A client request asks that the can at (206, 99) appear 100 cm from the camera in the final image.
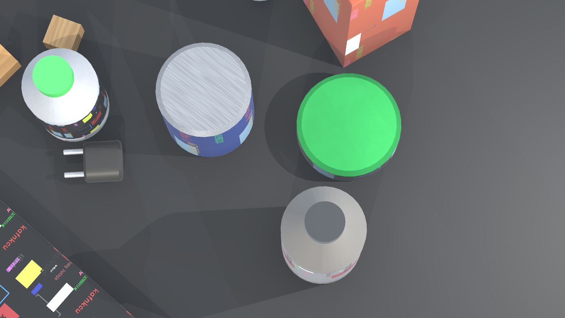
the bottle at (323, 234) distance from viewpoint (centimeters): 129
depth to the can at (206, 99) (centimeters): 136
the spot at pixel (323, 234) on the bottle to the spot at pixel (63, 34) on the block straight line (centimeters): 31
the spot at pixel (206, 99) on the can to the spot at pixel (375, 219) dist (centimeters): 19
